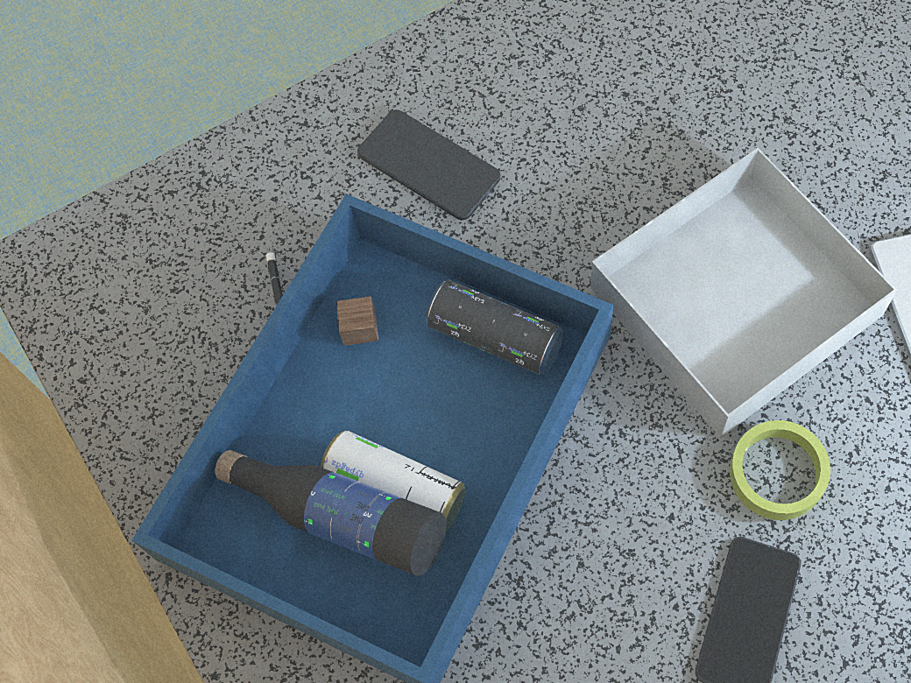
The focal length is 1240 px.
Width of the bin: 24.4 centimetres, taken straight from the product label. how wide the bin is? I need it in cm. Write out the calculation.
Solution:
Physical span ≈ 24.4 cm (from the question)
No estimate is needed, so the answer is 24.4 cm.
